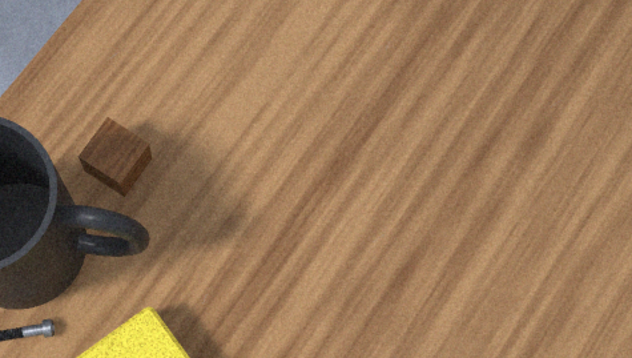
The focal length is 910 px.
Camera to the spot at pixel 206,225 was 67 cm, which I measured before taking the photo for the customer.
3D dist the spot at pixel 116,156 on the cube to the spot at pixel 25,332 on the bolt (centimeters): 14
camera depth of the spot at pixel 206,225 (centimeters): 67
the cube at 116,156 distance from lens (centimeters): 64
